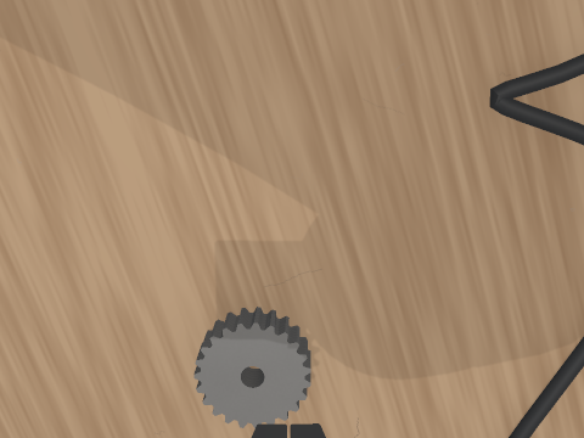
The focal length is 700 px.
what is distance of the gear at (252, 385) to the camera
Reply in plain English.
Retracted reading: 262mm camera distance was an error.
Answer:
Roughly 249mm from the viewpoint.
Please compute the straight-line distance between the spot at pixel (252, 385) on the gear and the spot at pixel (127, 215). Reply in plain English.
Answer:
Around 74mm, point to point.
